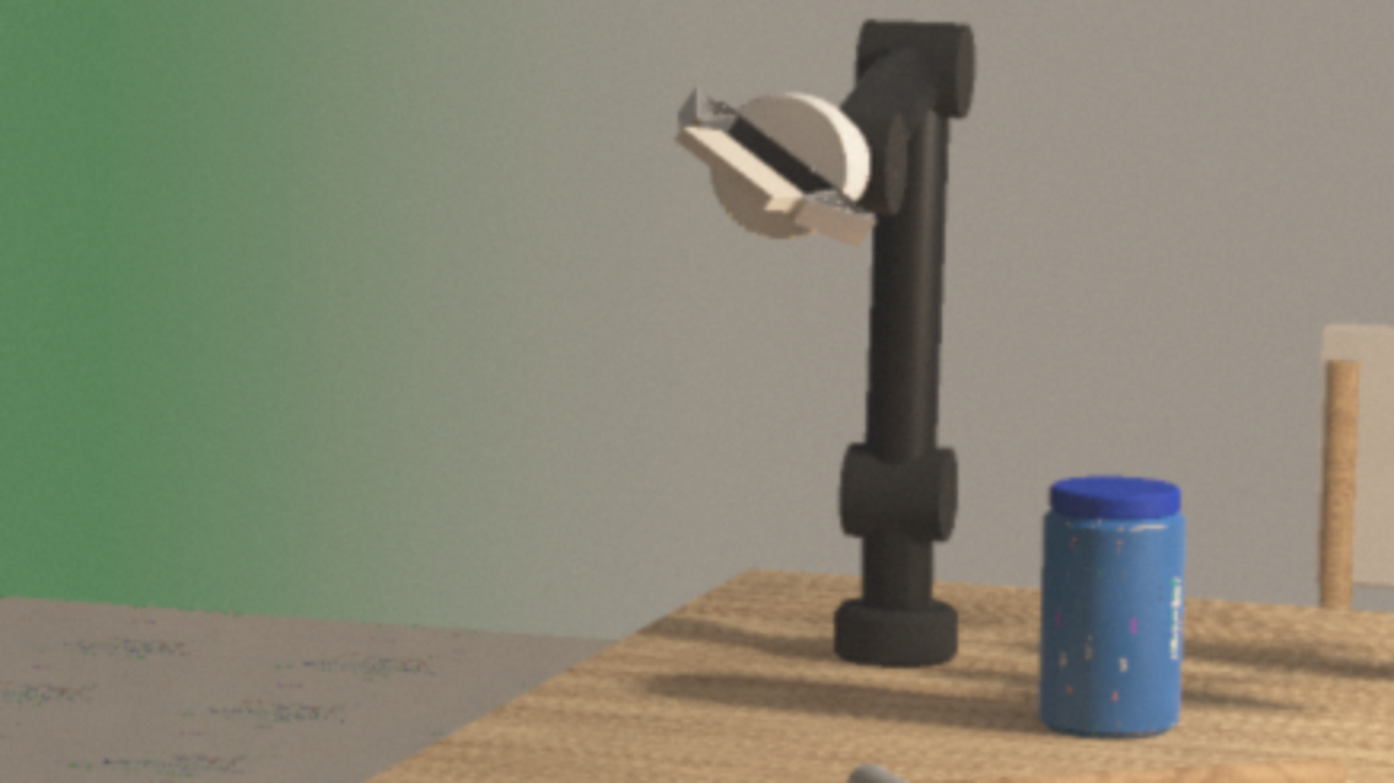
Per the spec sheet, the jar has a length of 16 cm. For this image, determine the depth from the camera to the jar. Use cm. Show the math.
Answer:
Real size ≈ 16.0 cm (from the question)
Edges: (1108, 737), (1115, 480)
Size in pixels = √((1115 - 1108)² + (737 - 480)²) = 257 px
Focal length ≈ 6030 px
Depth = focal length × real size / size in pixels = 6030 × 16.0 / 257 = 375.4 cm
